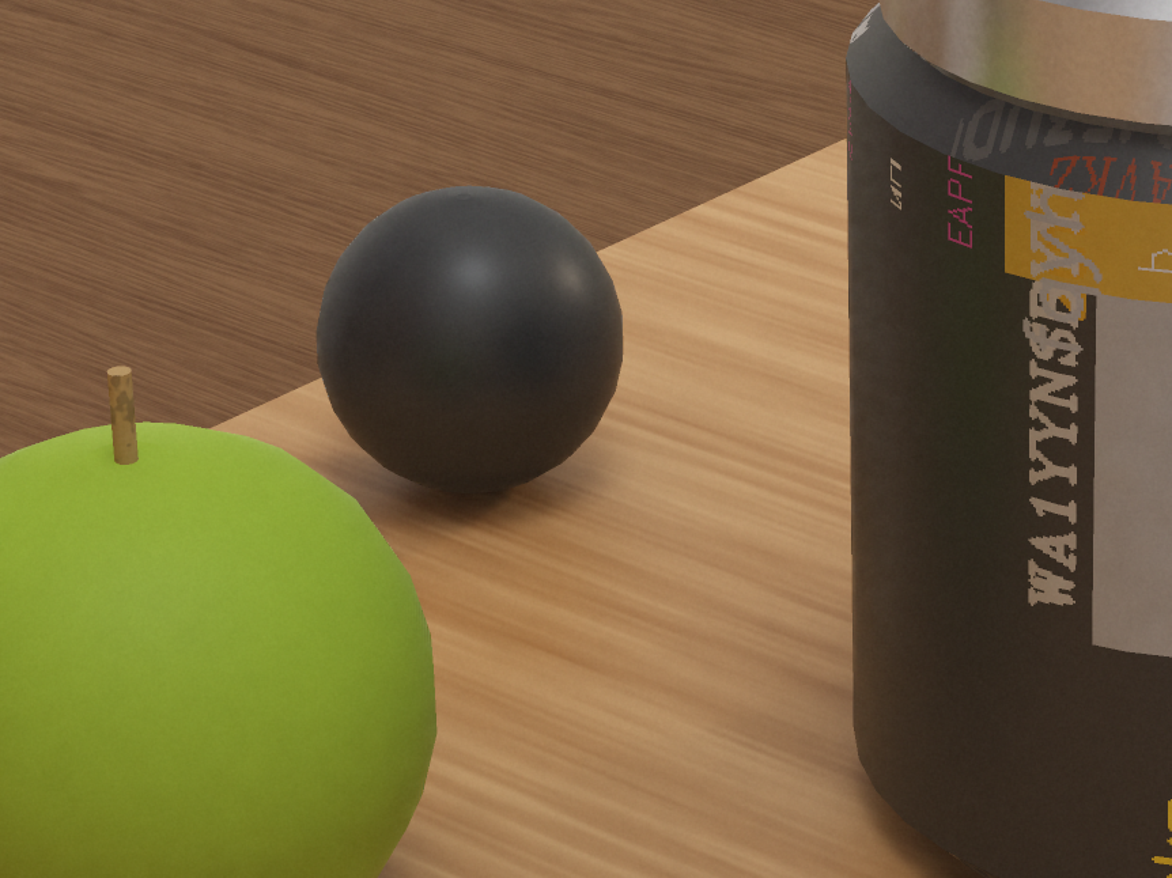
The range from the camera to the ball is 0.587 m.
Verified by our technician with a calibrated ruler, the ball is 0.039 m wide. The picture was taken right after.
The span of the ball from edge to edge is 0.039 m.
